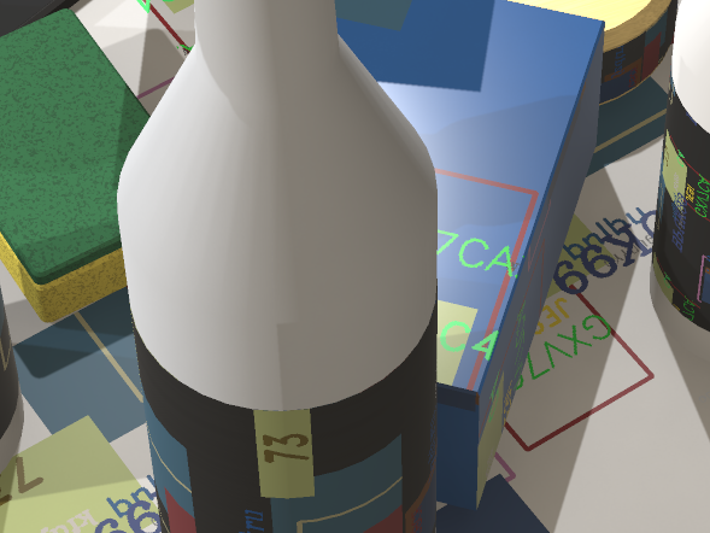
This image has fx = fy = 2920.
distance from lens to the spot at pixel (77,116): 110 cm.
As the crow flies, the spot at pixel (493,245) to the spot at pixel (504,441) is 8 cm.
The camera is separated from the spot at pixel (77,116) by 110 cm.
